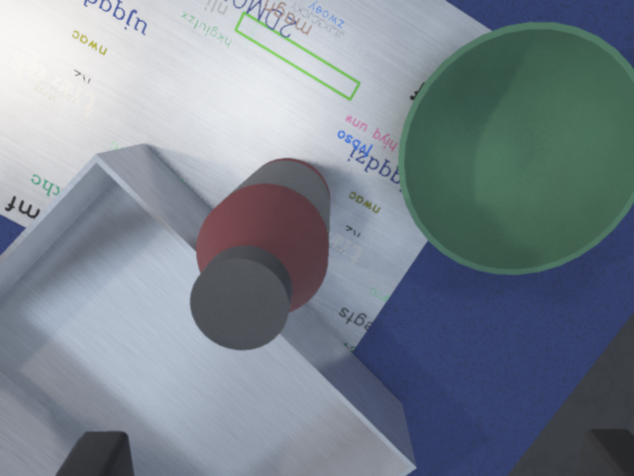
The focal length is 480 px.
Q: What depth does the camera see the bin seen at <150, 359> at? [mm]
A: 324 mm
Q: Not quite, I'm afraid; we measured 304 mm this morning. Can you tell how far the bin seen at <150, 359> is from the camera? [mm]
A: 304 mm
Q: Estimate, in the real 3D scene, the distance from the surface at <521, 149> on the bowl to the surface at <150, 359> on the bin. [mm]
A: 255 mm
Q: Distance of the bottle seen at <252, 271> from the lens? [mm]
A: 131 mm
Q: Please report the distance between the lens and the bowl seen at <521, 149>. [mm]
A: 259 mm
